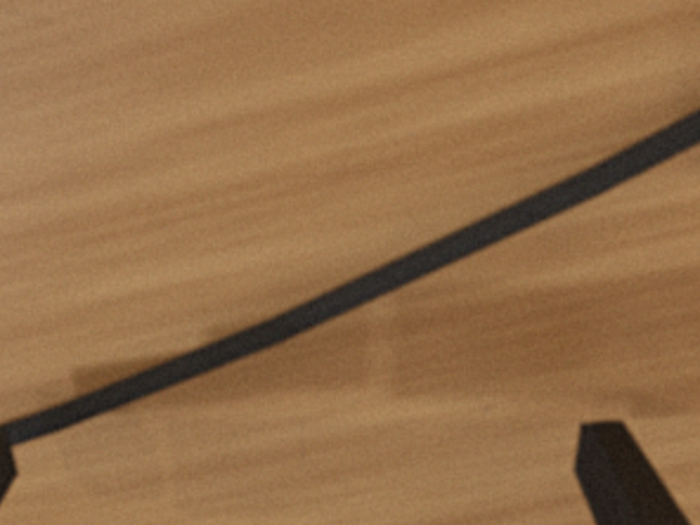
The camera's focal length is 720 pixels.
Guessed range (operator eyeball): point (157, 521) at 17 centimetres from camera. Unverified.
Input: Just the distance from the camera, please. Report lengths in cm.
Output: 15.1 centimeters.
